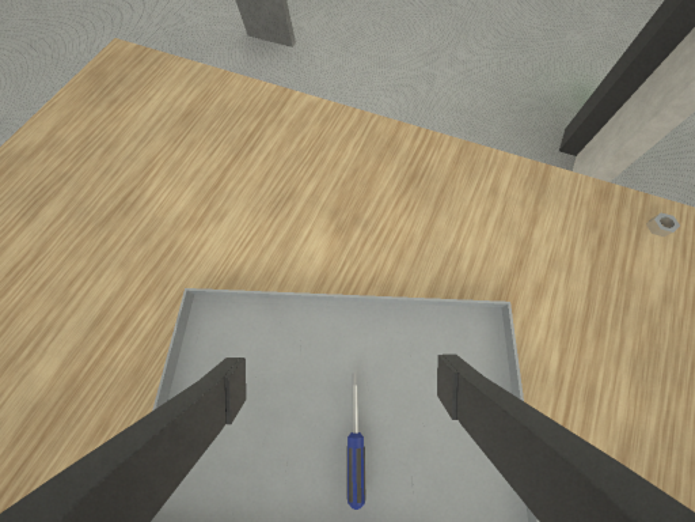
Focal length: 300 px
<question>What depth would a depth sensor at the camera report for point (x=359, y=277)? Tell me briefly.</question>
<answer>Estimated at 30.8 cm.</answer>
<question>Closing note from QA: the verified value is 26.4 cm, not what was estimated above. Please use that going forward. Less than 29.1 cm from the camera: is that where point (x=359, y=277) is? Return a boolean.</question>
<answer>true</answer>
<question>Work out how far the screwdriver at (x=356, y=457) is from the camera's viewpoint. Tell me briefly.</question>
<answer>20.3 cm from the camera.</answer>
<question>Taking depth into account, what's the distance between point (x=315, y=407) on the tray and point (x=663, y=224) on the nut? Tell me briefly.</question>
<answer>It comes to 33 cm.</answer>
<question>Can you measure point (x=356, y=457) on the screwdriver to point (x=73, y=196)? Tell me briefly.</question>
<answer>Straight line: 37.3 cm.</answer>
